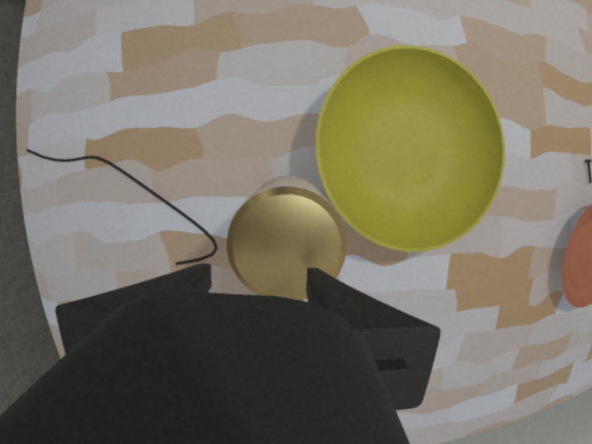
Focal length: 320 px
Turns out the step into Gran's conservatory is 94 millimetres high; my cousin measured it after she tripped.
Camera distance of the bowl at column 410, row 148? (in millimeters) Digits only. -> 277
